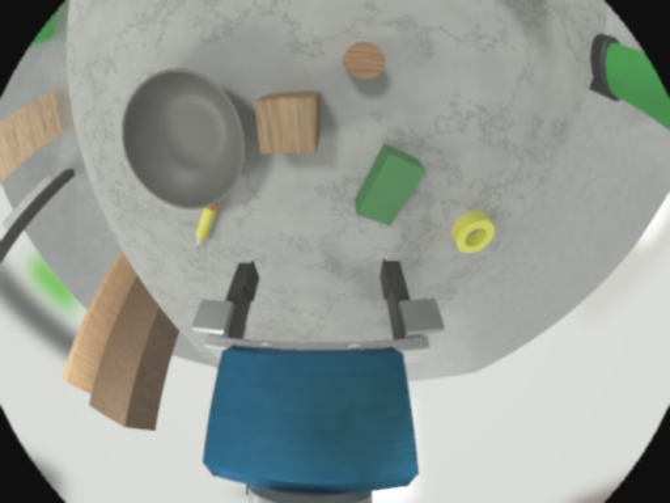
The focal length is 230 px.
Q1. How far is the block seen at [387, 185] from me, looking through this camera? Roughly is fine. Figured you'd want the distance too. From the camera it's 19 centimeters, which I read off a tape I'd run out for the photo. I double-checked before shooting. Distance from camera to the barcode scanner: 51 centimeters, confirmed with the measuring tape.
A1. 19 centimeters

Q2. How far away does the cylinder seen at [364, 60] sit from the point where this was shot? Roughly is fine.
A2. 12 centimeters

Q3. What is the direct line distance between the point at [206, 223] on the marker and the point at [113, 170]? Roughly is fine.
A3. 16 centimeters

